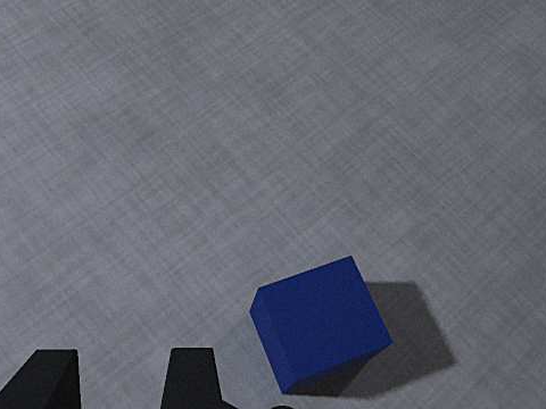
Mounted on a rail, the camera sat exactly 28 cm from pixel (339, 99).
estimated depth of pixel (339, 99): 28 cm
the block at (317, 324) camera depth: 21 cm
